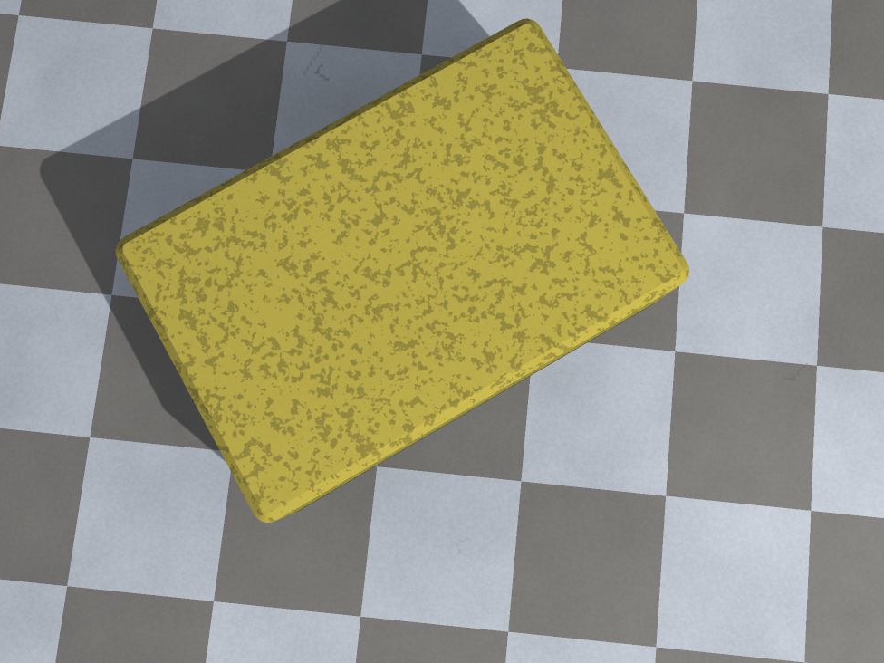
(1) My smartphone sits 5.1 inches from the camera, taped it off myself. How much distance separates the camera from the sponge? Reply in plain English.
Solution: The sponge sits 9.2 inches from the camera.
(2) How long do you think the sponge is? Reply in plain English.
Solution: Along its longest axis, the sponge measures 4.1 inches.
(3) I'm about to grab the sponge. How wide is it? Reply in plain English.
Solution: The span of the sponge from edge to edge is 2.7 inches.
